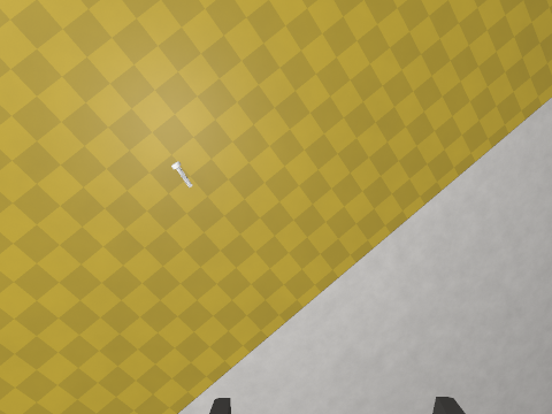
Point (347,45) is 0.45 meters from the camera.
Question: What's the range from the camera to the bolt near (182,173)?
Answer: ~0.428 meters.

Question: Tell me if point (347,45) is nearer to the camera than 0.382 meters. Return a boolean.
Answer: False

